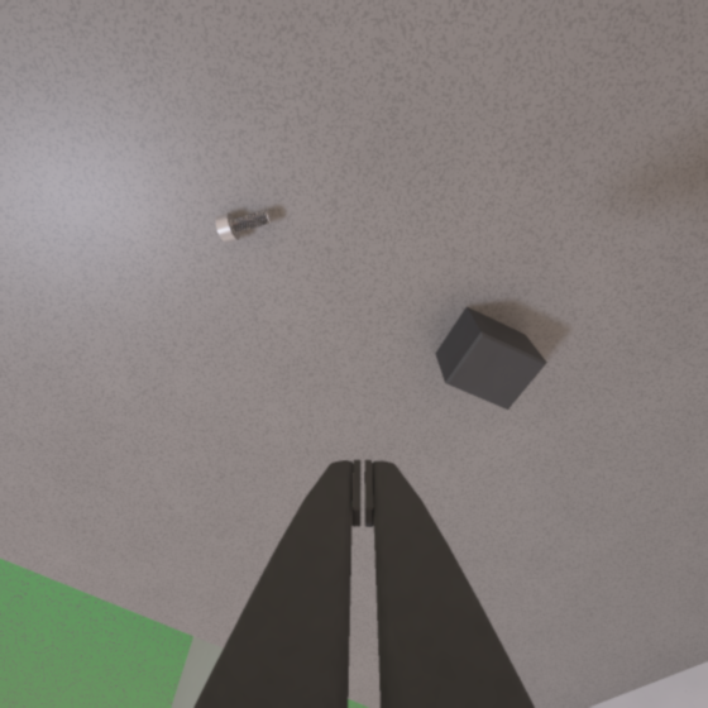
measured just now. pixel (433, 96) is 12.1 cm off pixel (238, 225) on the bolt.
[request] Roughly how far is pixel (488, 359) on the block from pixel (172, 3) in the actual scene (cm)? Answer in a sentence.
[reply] It comes to 23.5 centimetres.
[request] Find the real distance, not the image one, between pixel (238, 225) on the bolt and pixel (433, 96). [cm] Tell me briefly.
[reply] From what you told me, 12.1 centimetres.
